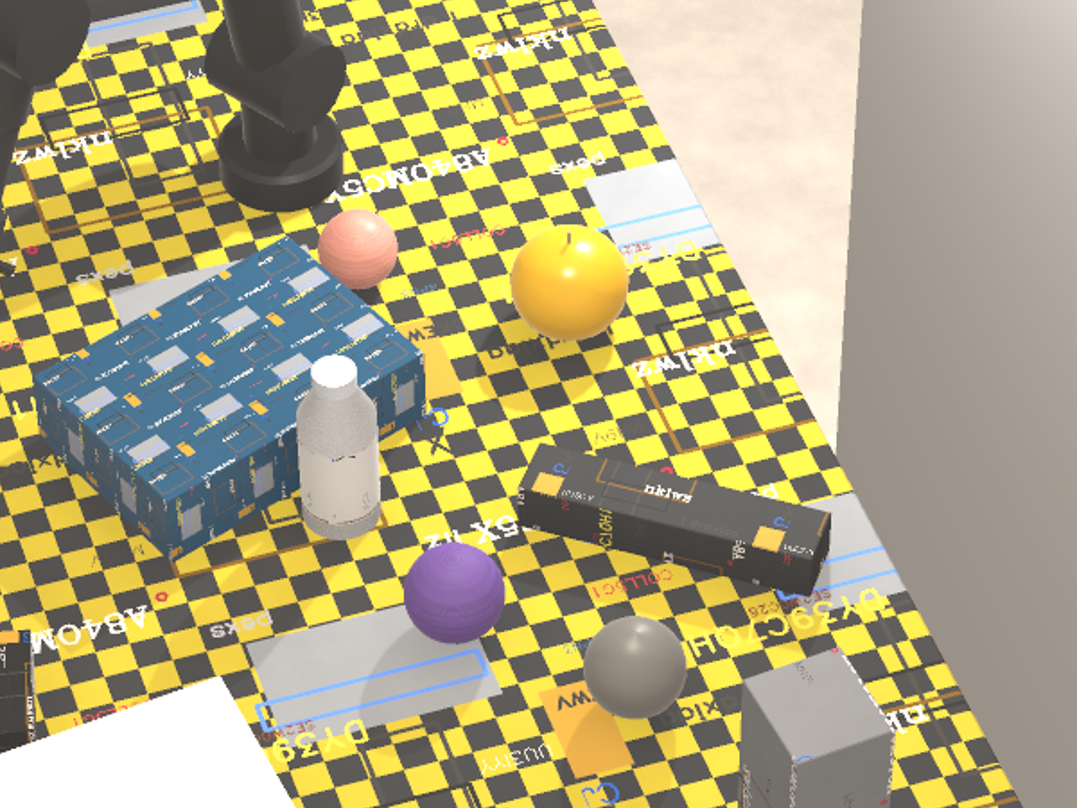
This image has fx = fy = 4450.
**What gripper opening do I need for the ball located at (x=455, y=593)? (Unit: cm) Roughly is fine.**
6

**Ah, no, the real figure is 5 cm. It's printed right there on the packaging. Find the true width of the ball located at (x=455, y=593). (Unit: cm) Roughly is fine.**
5

